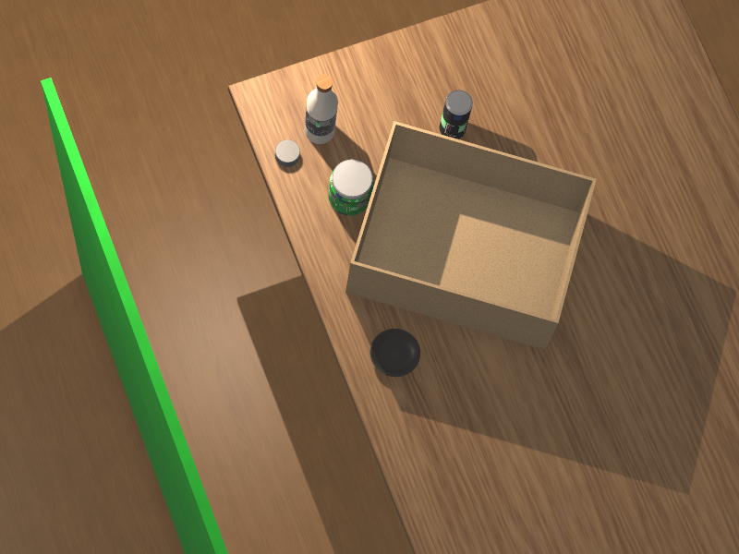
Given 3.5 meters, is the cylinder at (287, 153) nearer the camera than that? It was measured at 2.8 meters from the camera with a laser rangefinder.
Yes.
